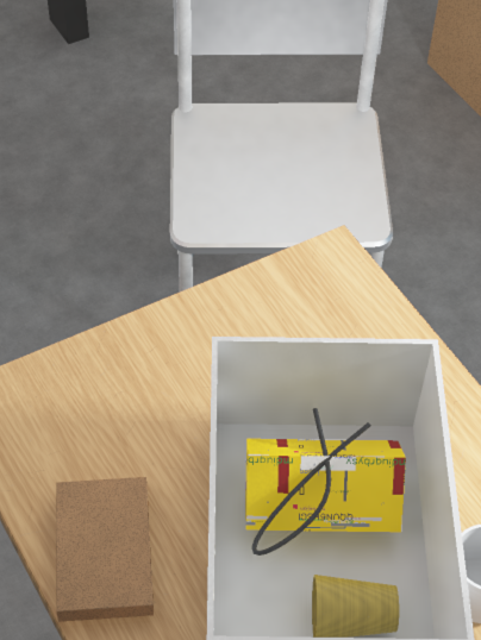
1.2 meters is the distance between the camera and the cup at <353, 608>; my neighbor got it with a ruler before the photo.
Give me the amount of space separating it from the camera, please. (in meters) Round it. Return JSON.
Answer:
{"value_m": 1.2}
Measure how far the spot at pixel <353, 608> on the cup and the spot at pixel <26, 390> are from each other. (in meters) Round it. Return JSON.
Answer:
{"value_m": 0.5}
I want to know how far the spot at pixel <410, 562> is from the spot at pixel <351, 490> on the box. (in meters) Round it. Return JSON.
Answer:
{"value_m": 0.1}
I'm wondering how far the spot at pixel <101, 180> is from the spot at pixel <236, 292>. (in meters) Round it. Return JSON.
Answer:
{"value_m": 1.4}
